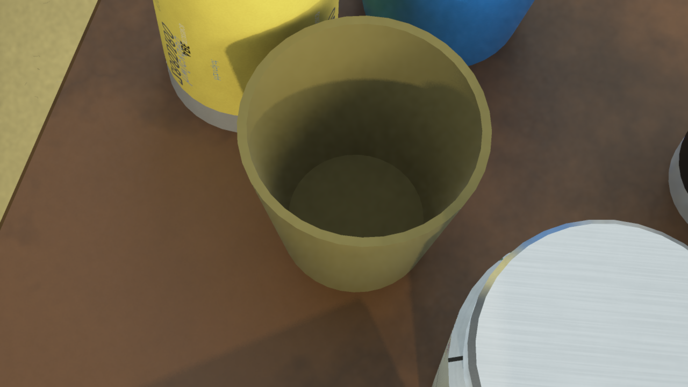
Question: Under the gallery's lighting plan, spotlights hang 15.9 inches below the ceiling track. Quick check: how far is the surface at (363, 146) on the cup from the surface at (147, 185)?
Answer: 3.2 inches

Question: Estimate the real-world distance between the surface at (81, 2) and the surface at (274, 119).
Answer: 43.6 inches

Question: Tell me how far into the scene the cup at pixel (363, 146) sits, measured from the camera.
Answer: 18.7 inches

